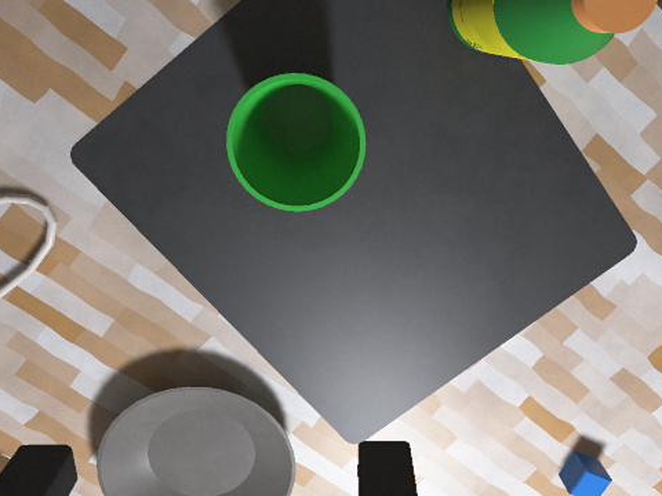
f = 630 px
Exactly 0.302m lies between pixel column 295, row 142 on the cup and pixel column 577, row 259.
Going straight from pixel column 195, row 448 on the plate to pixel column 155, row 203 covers 0.267m.
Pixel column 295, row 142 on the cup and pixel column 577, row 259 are 0.302m apart.
